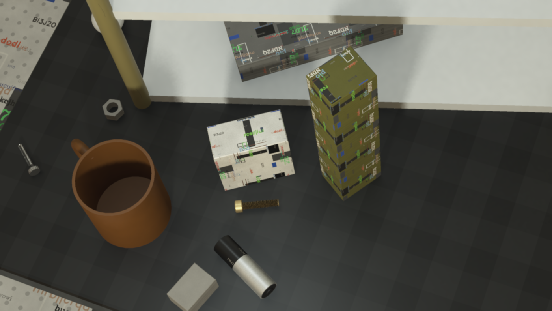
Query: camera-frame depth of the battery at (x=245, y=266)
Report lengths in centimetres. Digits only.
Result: 106.2
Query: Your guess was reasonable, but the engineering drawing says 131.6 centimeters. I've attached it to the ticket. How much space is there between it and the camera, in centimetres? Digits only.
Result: 131.6
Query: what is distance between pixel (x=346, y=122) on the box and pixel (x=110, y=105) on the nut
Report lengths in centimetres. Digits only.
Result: 39.6
